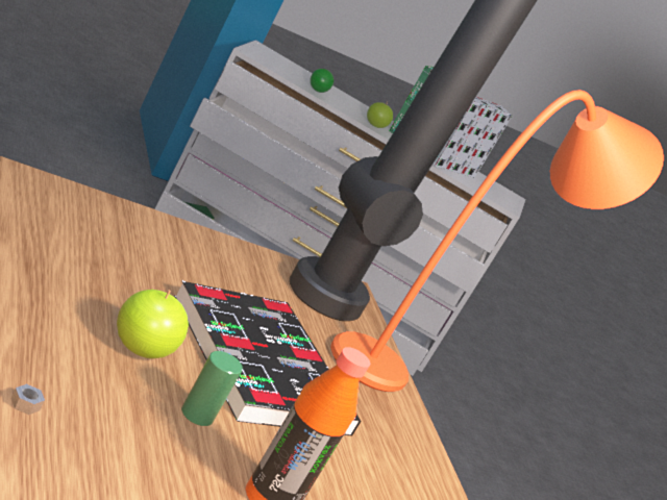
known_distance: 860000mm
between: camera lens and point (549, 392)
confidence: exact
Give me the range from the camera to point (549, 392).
I think there's been a mix-up: it looks like 3612mm, not 860000mm.
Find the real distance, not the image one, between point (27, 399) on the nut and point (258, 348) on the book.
About 344mm
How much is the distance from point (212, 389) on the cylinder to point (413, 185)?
About 475mm
